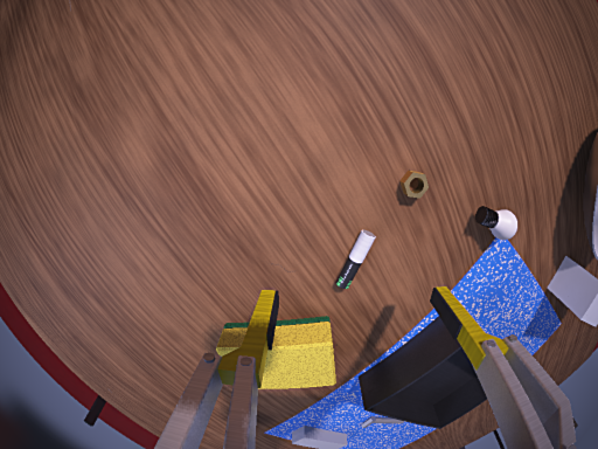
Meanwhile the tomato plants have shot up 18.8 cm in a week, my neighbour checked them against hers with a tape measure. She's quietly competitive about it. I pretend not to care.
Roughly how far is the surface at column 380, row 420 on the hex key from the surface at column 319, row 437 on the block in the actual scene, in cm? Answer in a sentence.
My estimate is 8.7 cm.
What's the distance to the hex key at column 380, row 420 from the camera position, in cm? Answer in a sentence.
The depth is 26.8 cm.
